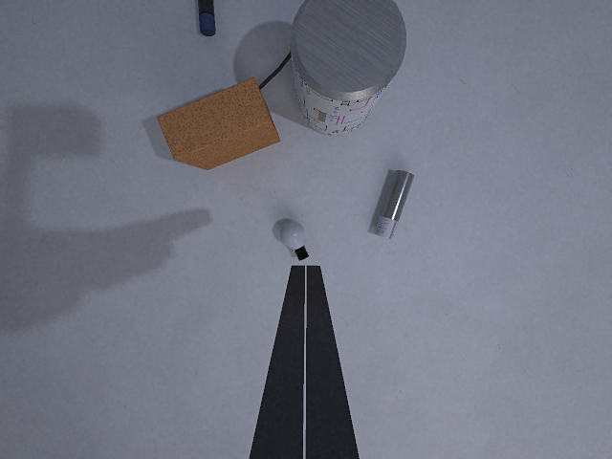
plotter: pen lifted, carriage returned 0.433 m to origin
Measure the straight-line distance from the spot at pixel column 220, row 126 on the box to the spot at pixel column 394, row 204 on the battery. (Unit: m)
Approximately 0.168 m.
